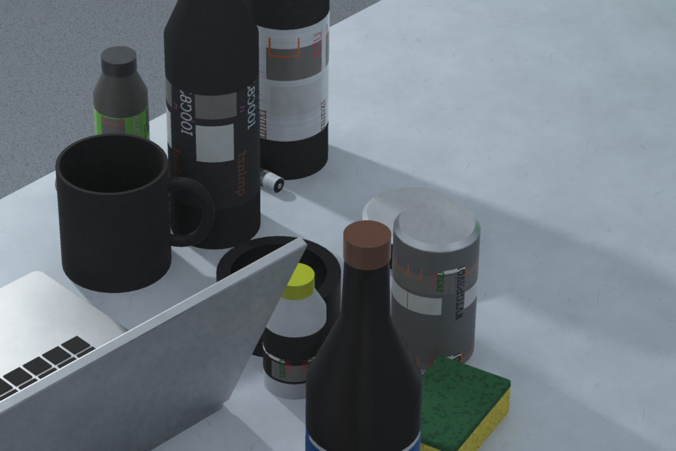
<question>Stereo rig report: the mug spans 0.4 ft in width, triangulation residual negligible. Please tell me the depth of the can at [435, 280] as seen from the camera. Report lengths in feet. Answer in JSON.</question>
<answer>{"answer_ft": 5.8}</answer>
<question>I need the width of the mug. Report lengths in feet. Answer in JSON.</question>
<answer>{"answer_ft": 0.4}</answer>
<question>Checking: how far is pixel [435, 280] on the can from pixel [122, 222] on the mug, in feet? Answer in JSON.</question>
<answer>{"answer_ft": 0.9}</answer>
